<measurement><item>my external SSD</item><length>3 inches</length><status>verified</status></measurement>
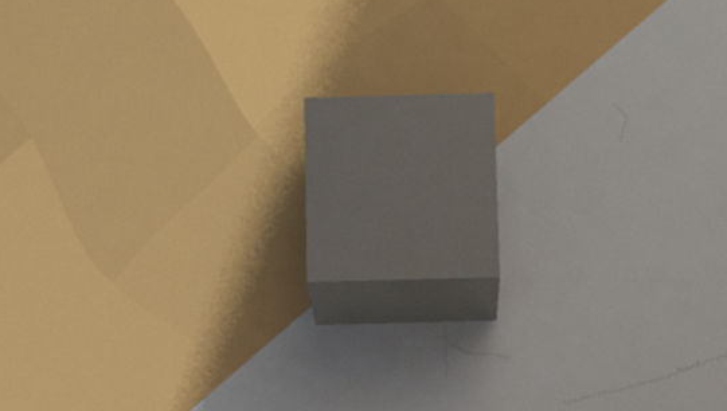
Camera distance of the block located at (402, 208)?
about 24 inches
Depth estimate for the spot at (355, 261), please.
about 24 inches
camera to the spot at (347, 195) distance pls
about 24 inches
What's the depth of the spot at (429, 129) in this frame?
about 24 inches
